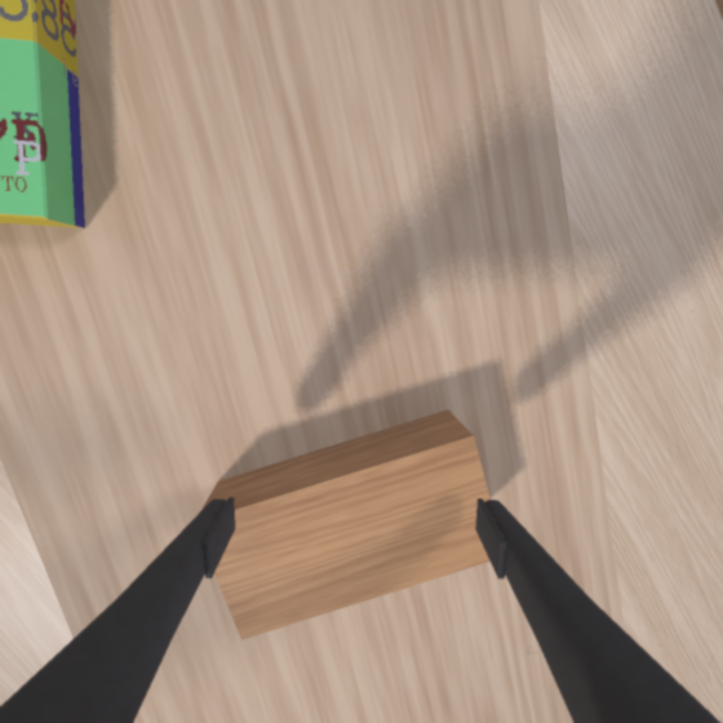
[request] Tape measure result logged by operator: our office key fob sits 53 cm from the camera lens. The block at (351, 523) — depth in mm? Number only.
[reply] 170
